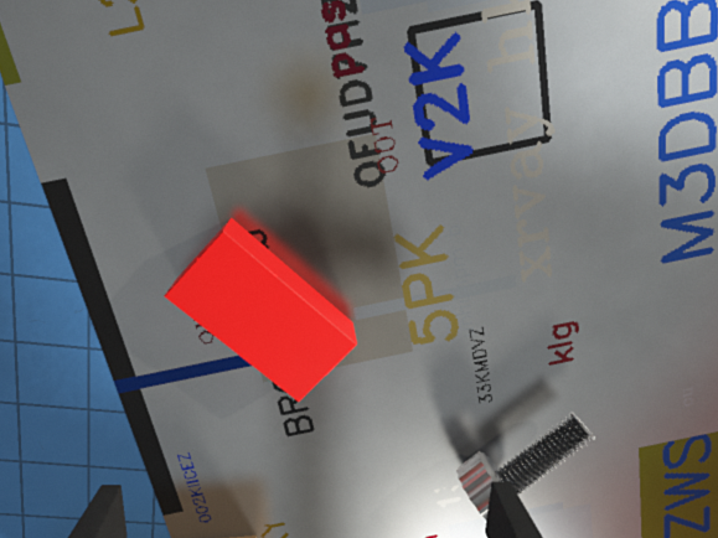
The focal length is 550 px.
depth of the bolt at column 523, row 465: 26.4 cm
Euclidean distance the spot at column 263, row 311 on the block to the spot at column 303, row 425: 7.7 cm
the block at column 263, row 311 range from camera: 22.7 cm
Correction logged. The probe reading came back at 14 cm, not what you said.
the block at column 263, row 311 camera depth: 14 cm
